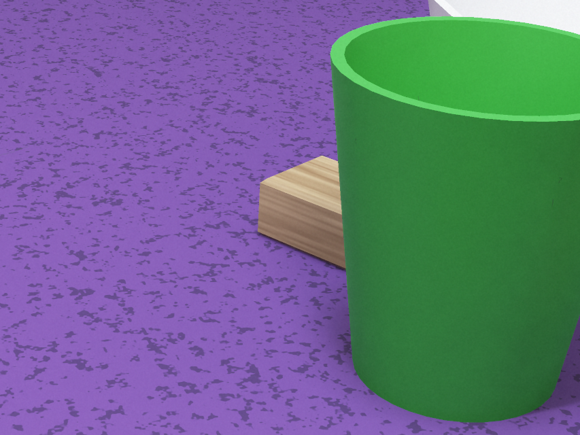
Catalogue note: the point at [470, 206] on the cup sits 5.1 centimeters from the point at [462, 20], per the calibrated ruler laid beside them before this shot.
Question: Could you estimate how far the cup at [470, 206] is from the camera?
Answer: 20.5 centimeters

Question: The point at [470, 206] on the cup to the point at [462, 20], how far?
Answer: 5.1 centimeters

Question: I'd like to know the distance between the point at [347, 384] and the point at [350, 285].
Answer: 1.8 centimeters

